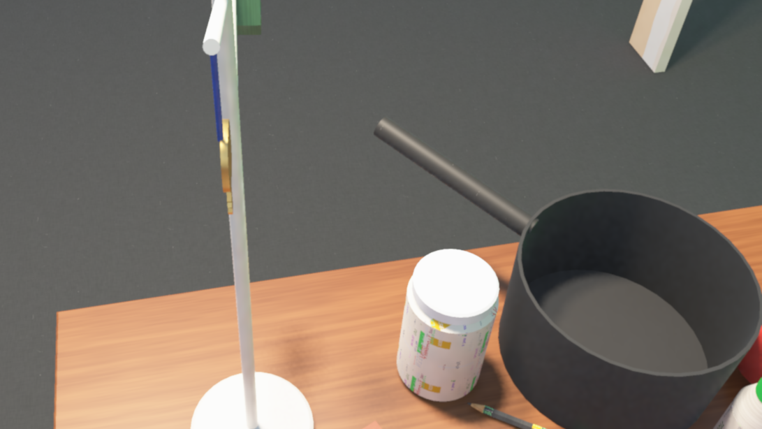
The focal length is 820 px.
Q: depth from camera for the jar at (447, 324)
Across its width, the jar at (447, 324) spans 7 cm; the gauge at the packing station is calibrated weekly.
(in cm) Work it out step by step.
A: Physical span ≈ 7.0 cm (your figure)
Endpoints: (403, 314), (490, 336)
Span in the image = √((490 − 403)² + (336 − 314)²) = 90 px
Distance from the camera = focal length × physical span ÷ span in the image = 820 × 7.0 ÷ 90 = 63.8 cm
